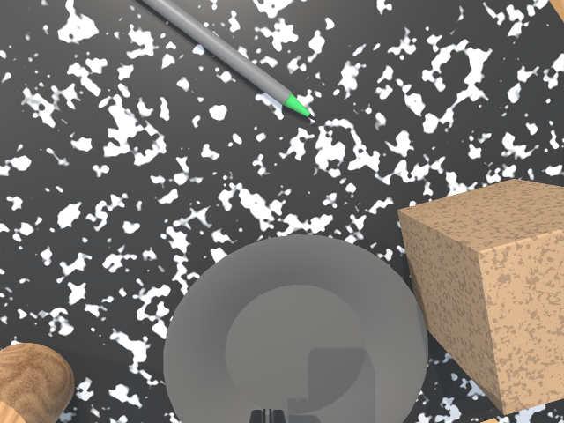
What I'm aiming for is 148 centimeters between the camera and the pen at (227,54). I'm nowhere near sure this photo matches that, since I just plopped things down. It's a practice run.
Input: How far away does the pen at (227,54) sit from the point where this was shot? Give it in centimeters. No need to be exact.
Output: Roughly 20 centimeters from the viewpoint.
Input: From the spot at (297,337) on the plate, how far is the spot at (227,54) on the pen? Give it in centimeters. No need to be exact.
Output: I get 16 centimeters.
